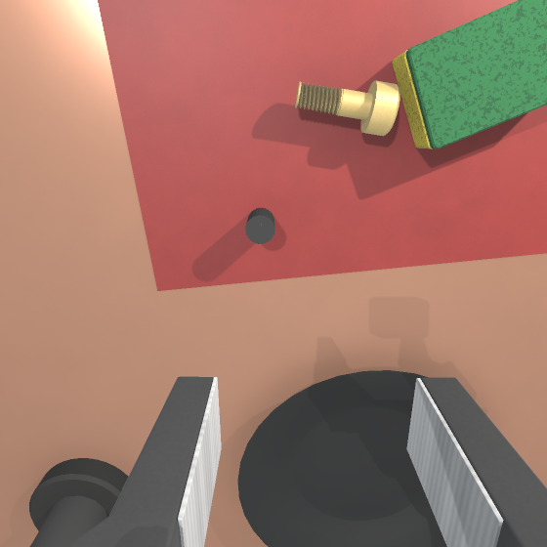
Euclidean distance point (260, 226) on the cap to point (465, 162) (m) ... 0.149
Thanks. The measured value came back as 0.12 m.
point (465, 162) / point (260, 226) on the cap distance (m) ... 0.12
